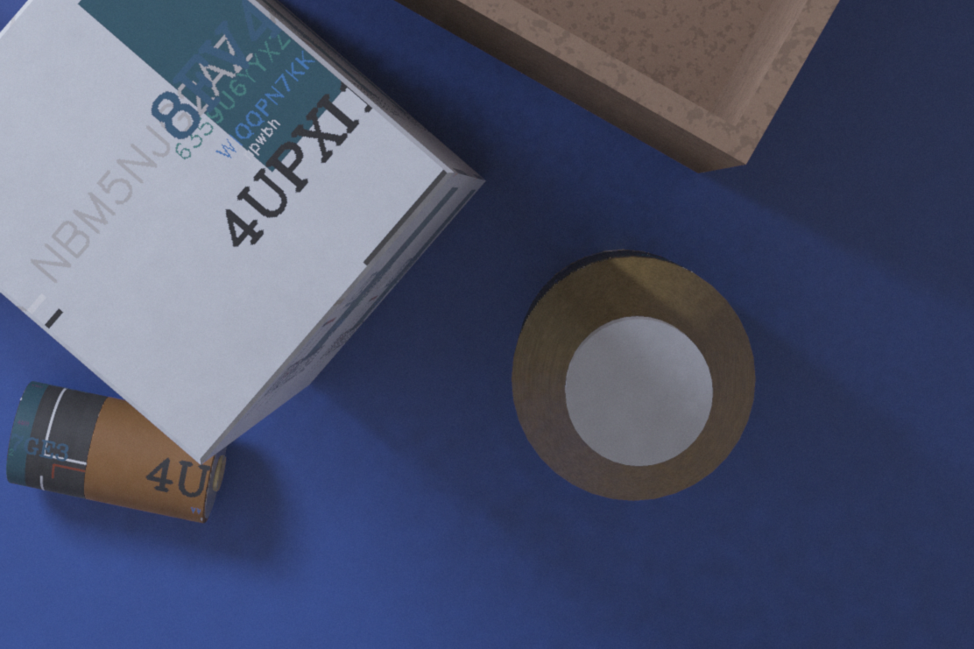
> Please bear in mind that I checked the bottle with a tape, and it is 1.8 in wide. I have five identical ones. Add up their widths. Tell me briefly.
That would be 9 in.
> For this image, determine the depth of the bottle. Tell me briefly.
The z-distance from the camera to the bottle is 18.1 in.
